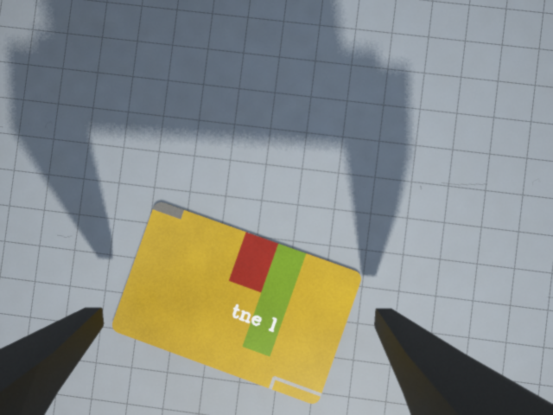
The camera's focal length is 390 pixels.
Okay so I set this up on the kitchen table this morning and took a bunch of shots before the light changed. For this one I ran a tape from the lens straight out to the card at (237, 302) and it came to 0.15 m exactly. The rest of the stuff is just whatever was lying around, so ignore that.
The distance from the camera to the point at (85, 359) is 0.152 m.
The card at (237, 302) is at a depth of 0.15 m.
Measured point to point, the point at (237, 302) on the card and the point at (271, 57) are 0.097 m apart.
